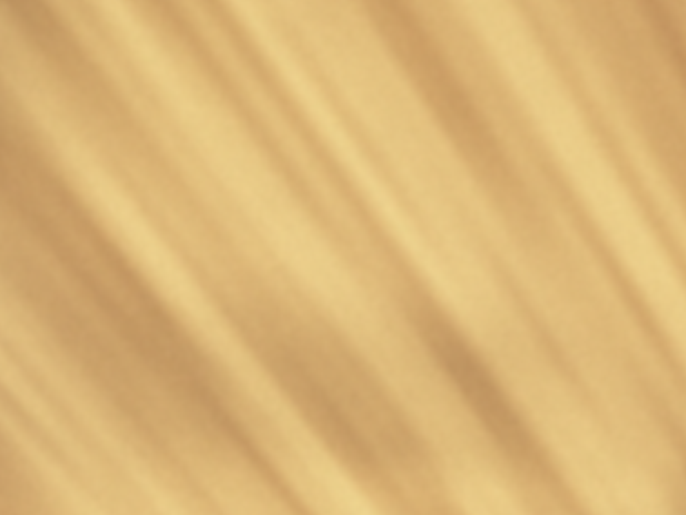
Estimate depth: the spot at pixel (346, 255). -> 12.3cm
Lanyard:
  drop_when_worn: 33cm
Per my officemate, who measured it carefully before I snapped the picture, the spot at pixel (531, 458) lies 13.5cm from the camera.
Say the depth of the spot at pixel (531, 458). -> 13.5cm
